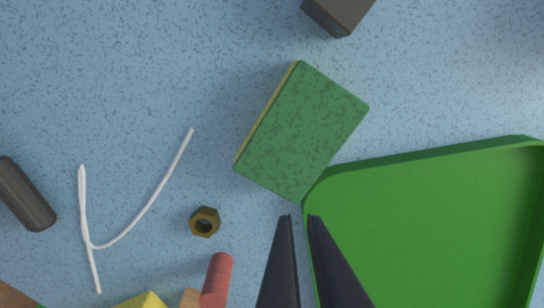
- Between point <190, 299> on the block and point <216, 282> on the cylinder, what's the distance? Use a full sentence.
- The Euclidean distance from point <190, 299> on the block to point <216, 282> on the cylinder measures 0.068 m.
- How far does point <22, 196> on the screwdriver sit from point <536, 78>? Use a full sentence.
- Measured in 3D, the distance from point <22, 196> on the screwdriver to point <536, 78> is 0.437 m.
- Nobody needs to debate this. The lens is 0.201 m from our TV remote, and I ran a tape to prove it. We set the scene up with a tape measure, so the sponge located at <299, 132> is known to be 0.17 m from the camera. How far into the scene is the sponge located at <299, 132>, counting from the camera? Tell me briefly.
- The depth of the sponge located at <299, 132> is 0.17 m.
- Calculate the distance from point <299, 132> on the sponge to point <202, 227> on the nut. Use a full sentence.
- A string stretched from point <299, 132> on the sponge to point <202, 227> on the nut would measure 0.137 m.
